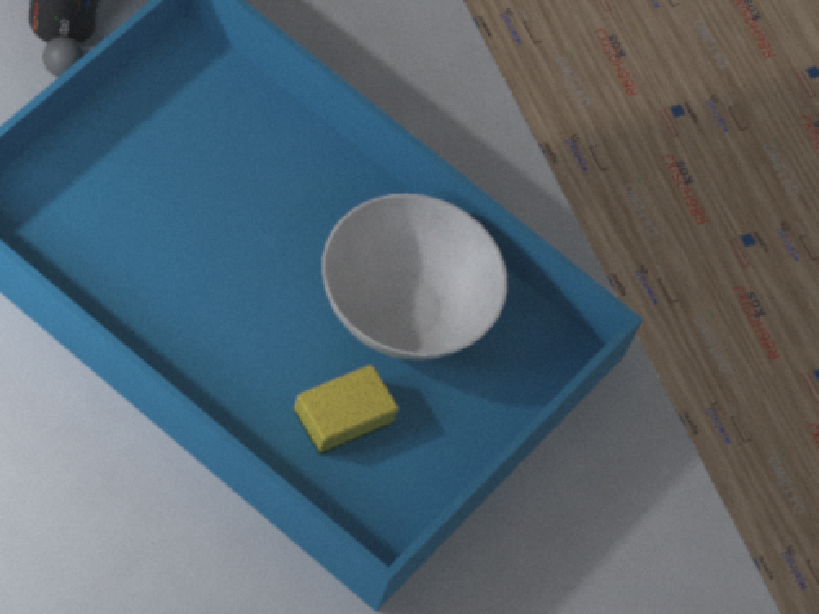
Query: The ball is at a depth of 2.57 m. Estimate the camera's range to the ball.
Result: 2.57 m
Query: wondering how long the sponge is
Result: about 0.08 m
